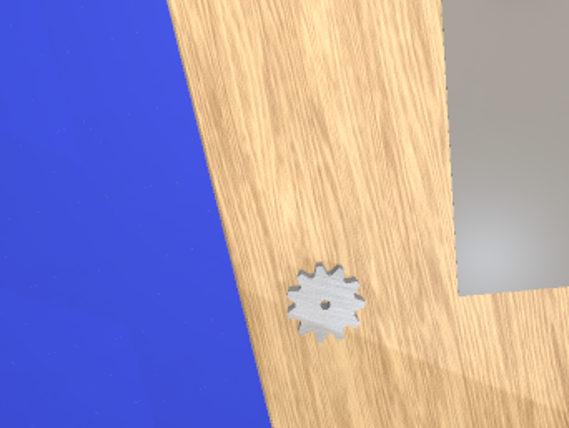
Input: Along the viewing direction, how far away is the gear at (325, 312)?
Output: 39.7 cm
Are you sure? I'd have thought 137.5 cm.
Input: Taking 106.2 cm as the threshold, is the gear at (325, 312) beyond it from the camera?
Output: No
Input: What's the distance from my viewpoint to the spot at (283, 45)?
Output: 41 cm
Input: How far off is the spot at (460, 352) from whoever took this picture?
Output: 41.7 cm
